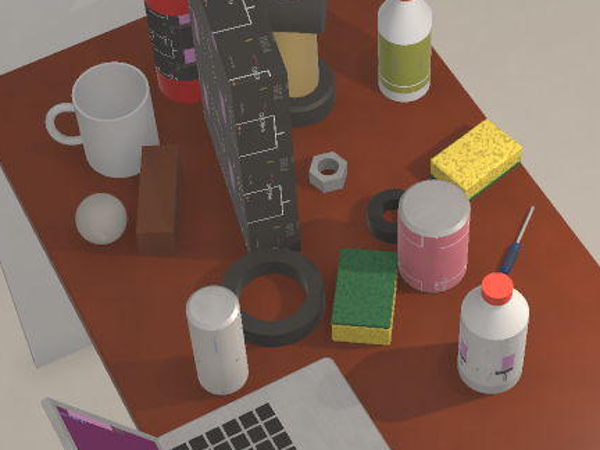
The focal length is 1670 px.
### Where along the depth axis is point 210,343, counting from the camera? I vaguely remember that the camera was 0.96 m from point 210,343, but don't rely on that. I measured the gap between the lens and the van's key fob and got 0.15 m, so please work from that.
Point 210,343 is at a depth of 1.65 m.

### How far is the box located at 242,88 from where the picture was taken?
The camera is separated from the box located at 242,88 by 1.6 m.

